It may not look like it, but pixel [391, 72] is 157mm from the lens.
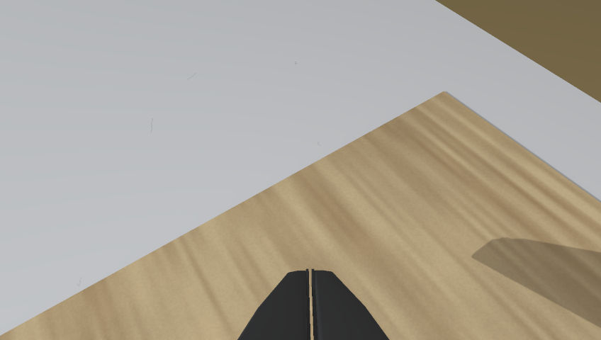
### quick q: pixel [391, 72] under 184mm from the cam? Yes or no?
Yes

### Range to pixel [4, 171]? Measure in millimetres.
143

